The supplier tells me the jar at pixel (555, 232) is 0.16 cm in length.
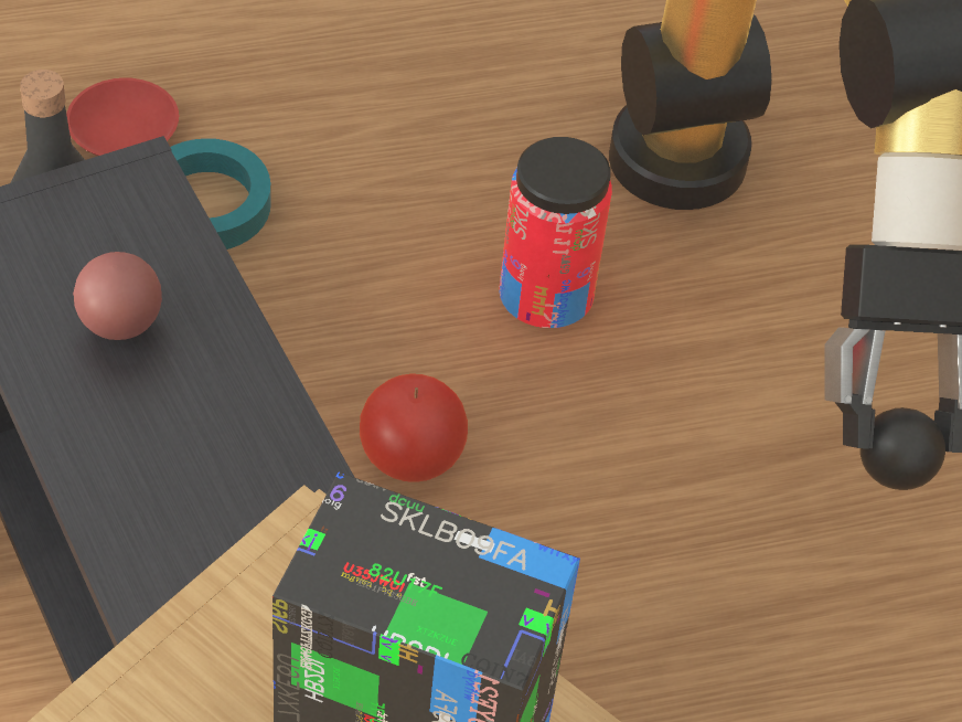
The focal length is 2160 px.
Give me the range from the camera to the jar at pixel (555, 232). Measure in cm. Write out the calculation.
0.16 cm can't be right, so I'll go by the picture.
Actual span: about 15.9 cm
Endpoints: (538, 325), (570, 137)
Apparent span = sqrt((570 - 538)^2 + (325 - 137)^2) = 191 px
Distance from the camera = focal length * actual span / apparent span = 2160 * 15.9 / 191 = 179.8 cm
